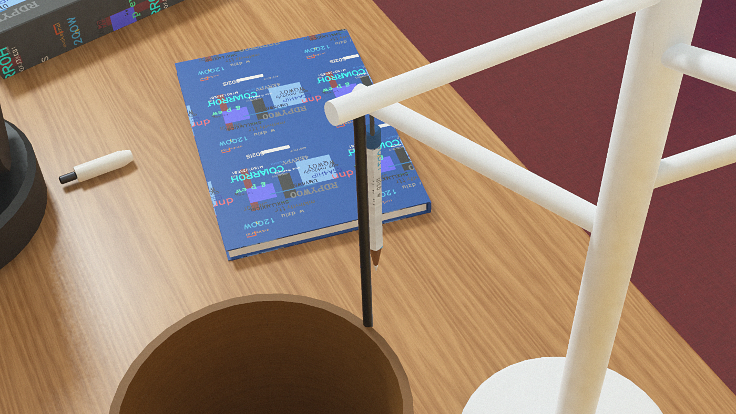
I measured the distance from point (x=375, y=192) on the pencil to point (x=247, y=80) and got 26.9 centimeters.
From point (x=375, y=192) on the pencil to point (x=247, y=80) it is 26.9 centimeters.
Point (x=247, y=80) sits 70.1 centimeters from the camera.
